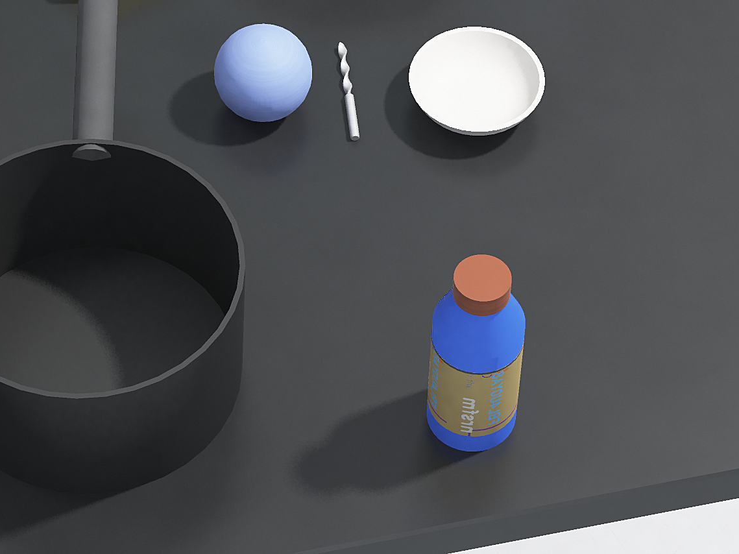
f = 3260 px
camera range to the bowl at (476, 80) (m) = 1.92
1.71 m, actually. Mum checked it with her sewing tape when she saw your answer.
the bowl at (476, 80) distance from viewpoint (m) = 1.71
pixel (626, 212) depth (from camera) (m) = 1.67
